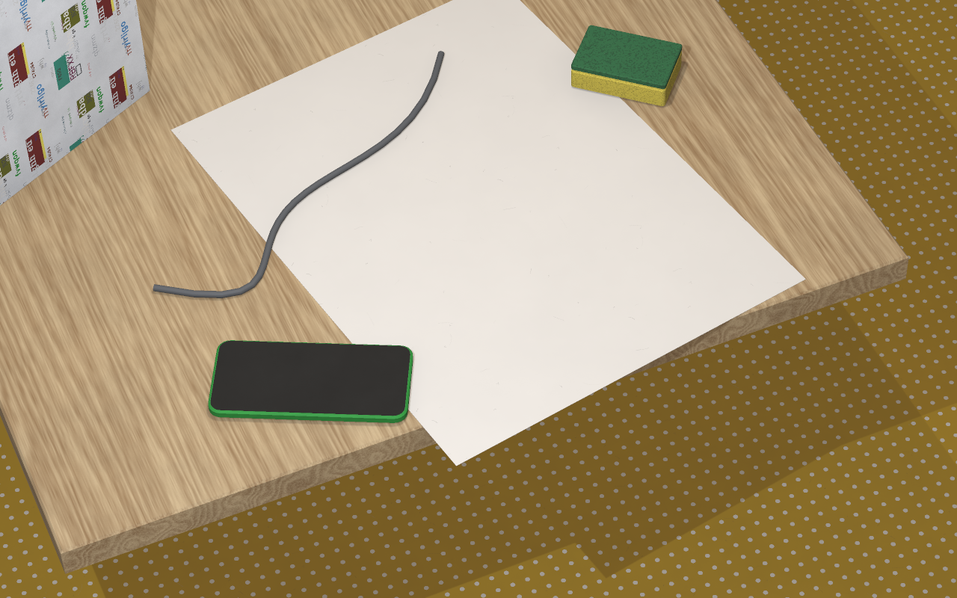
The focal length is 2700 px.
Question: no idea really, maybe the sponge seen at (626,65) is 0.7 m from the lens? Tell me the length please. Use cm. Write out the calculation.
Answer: Distance ≈ 235.6 cm
Endpoints: (575, 54), (676, 76)
Size in pixels = √((676 − 575)² + (76 − 54)²) = 103 px
Real size = distance × size in pixels / focal length = 235.6 × 103 / 2700 = 9.0 cm
